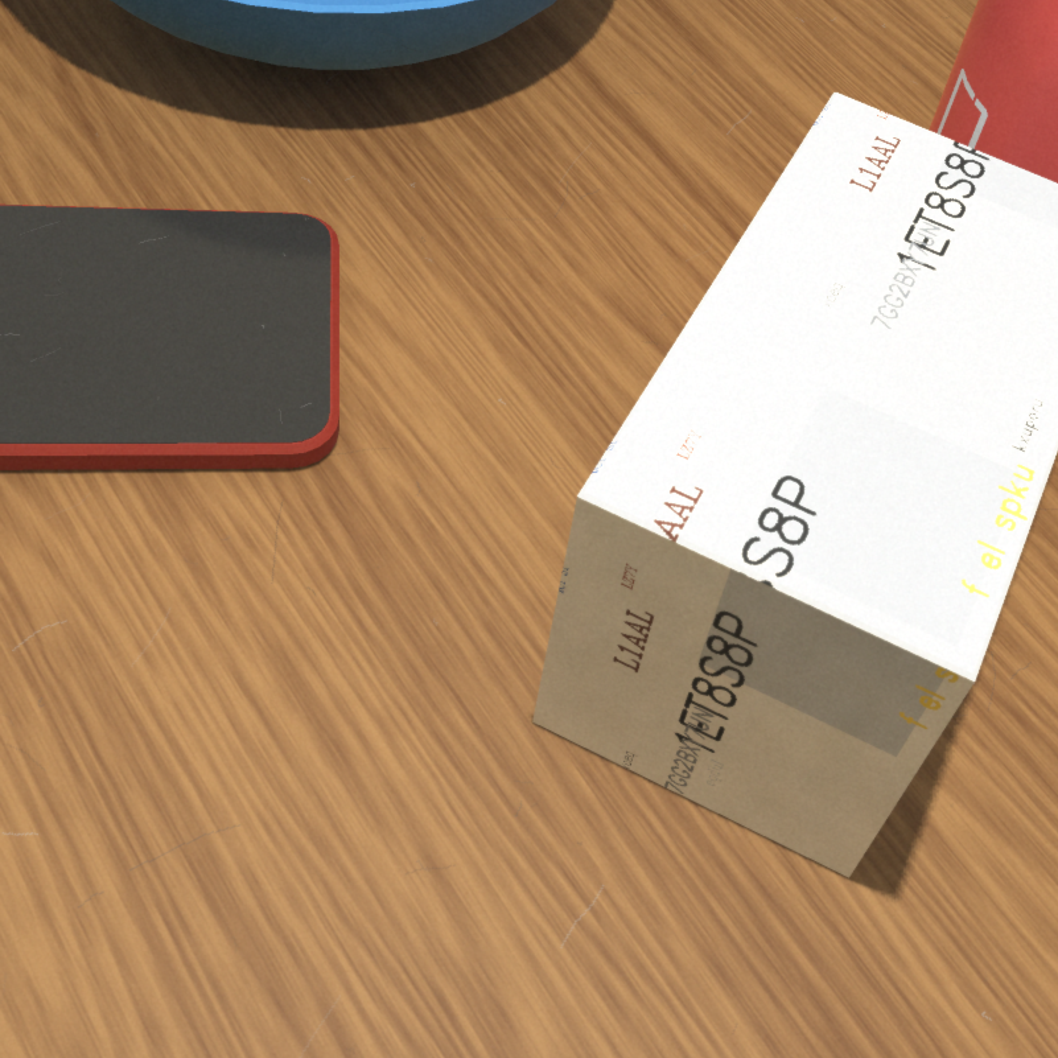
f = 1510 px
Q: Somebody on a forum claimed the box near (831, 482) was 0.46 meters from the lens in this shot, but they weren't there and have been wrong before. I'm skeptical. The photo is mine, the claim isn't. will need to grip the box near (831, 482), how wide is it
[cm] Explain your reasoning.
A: Depth ~ 26.0 cm
Opposite edges: (651, 379), (1017, 559)
Size in the image = sqrt((1017 - 651)**2 + (559 - 379)**2) = 408 px
Real size = depth * size in the image / focal length = 26.0 * 408 / 1510 = 7.0 cm
